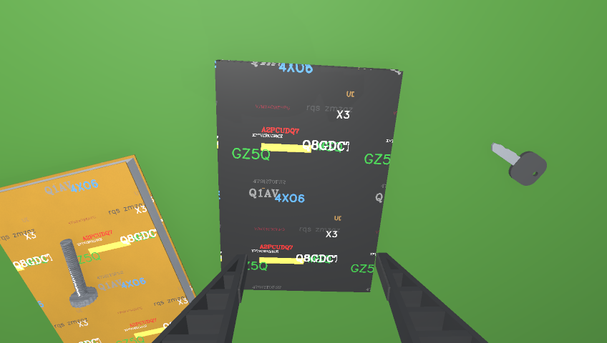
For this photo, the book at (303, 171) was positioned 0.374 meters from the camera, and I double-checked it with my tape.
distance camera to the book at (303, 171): 0.374 meters
